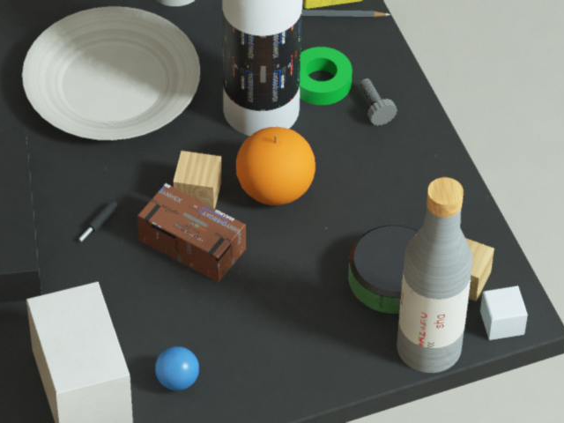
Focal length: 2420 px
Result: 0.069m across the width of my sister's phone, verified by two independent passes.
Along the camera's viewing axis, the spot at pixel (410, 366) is 2.2m out.
